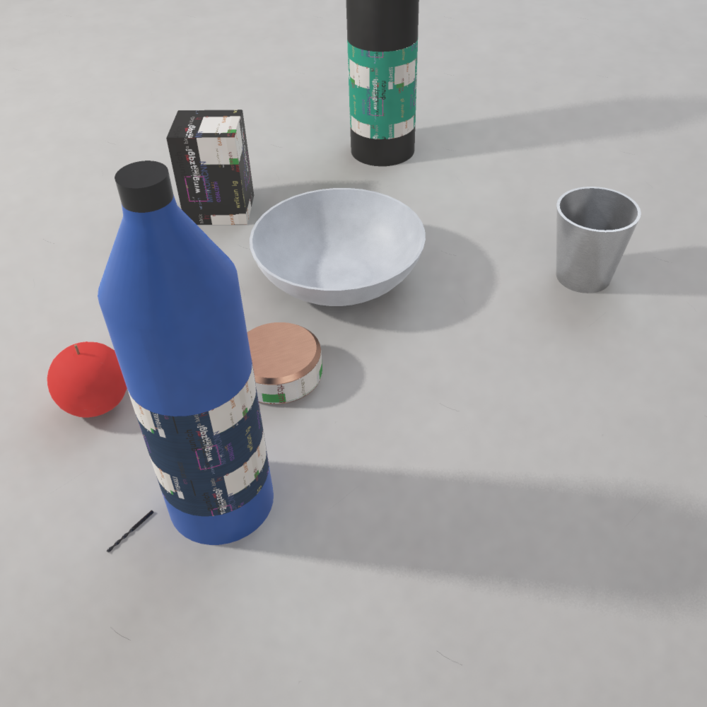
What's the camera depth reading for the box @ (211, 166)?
Approximately 891 millimeters.

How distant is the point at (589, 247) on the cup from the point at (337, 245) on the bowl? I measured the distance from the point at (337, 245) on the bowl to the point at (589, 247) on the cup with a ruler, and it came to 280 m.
That 280 m doesn't fit this picture. I'd estimate 283 millimeters.

